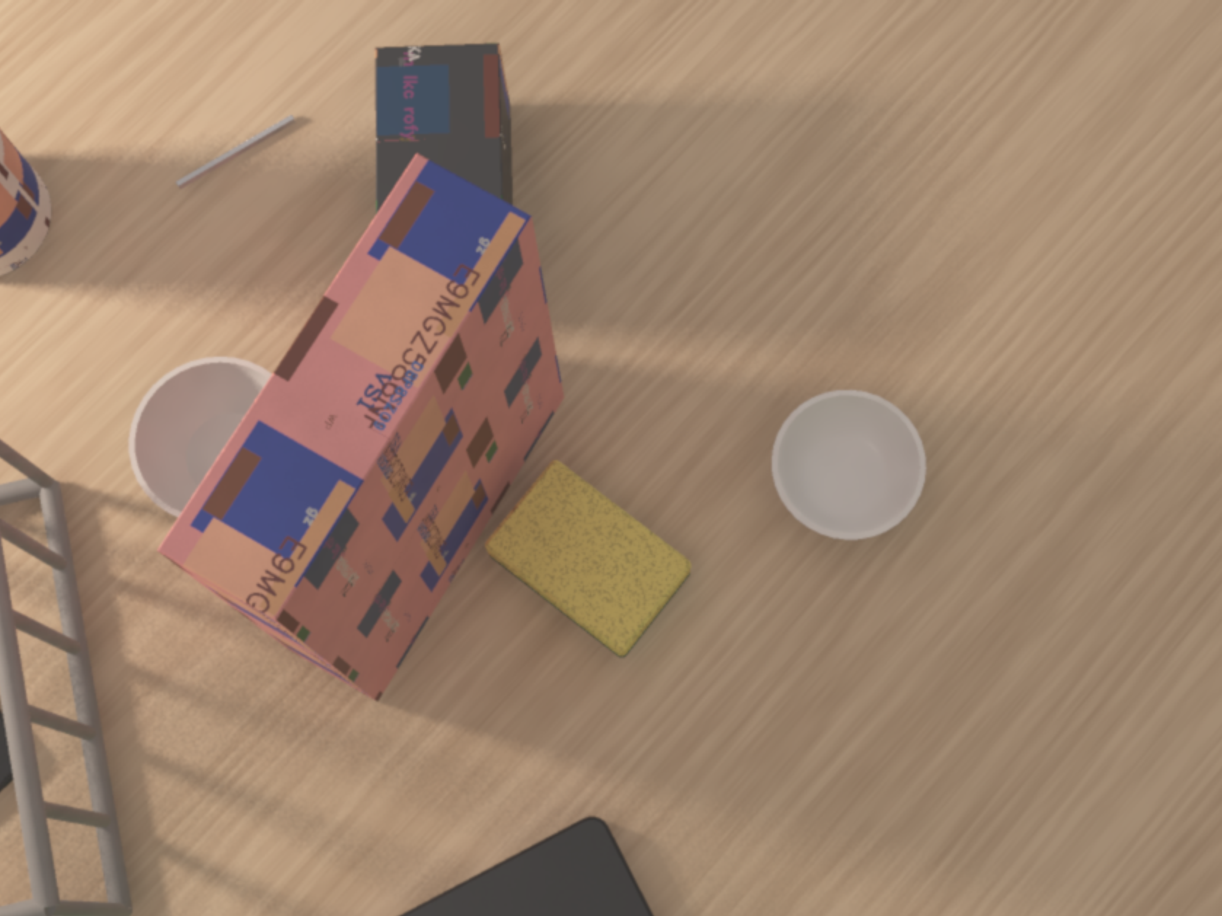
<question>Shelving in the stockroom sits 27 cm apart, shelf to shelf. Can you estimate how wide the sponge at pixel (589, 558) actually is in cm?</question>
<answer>roughly 6 cm</answer>
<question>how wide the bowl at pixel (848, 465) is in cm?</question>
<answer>roughly 8 cm</answer>
